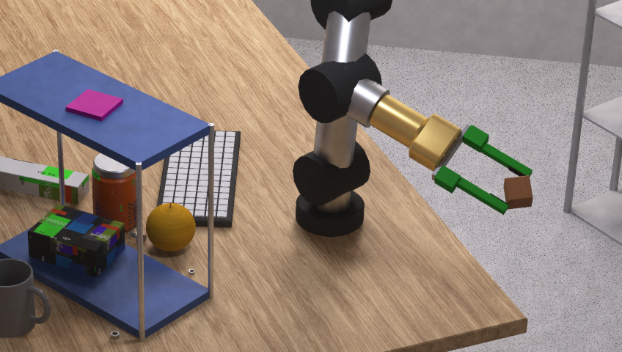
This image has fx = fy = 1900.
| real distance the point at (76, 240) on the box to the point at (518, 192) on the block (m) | 0.72 |
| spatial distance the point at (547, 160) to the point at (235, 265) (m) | 1.94 |
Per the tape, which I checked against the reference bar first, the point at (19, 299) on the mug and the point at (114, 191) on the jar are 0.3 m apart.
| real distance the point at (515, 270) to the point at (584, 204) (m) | 0.34 |
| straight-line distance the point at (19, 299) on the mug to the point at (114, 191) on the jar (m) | 0.3 |
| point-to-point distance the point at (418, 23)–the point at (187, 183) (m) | 2.09 |
